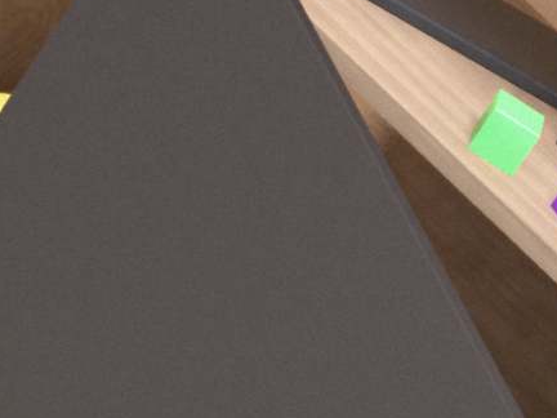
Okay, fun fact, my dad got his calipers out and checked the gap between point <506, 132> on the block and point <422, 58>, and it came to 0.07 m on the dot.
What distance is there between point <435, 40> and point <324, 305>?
0.31 m.
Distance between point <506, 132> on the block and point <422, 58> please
0.07 m.
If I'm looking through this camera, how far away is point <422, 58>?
2.7 m.
